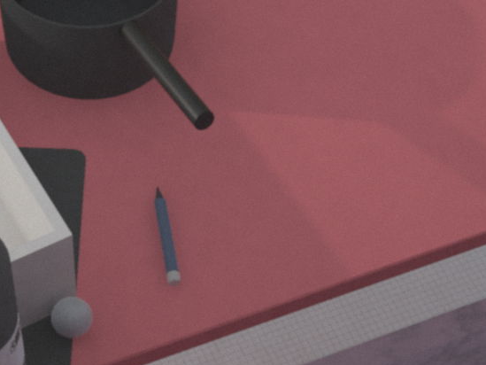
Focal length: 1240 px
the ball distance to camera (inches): 46.4
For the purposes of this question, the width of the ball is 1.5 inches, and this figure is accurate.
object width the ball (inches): 1.5
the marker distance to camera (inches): 48.6
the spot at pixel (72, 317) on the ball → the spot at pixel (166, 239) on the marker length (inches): 5.5
